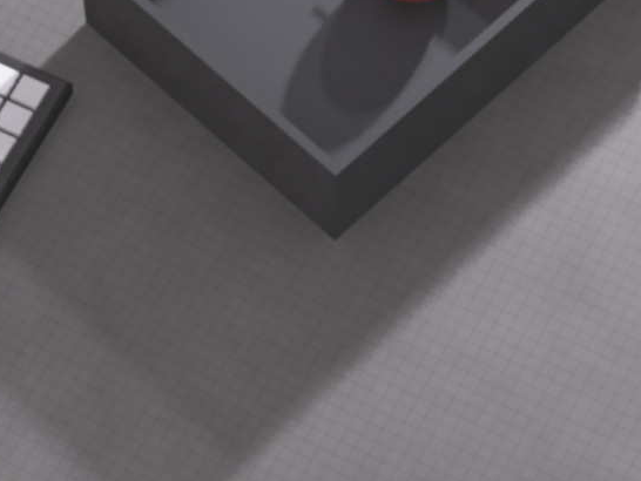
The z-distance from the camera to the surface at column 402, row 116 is 6 ft.
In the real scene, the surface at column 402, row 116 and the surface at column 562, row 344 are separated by 0.5 ft, point to point.
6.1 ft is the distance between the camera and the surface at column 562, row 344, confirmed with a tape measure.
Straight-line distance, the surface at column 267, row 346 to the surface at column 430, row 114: 0.5 ft.
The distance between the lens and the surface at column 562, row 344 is 6.1 ft.
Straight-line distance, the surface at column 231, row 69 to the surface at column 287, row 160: 0.3 ft.
